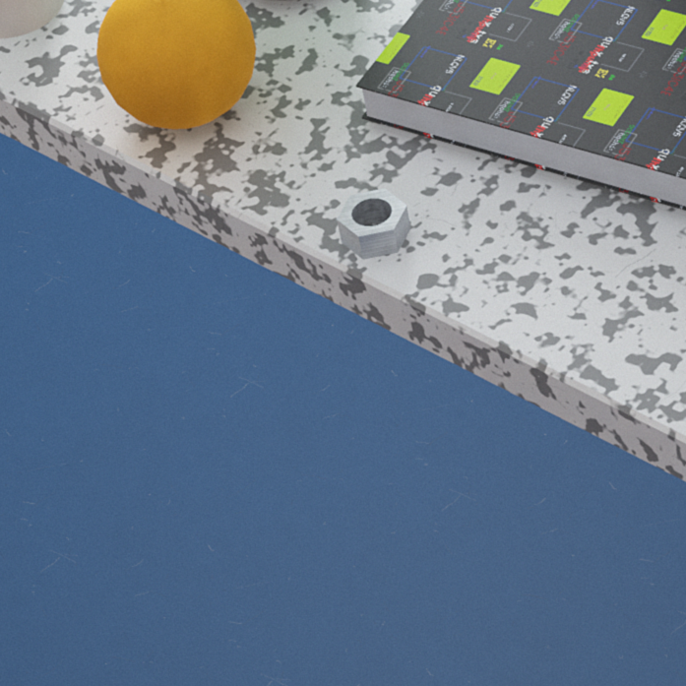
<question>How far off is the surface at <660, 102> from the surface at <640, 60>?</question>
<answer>~0.03 m</answer>
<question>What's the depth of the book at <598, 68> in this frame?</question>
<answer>~1.59 m</answer>
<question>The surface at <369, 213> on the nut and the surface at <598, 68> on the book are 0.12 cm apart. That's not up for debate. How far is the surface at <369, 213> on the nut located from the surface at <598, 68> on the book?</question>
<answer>I think there's been a mix-up: it looks like 0.12 m, not 0.12 cm.</answer>
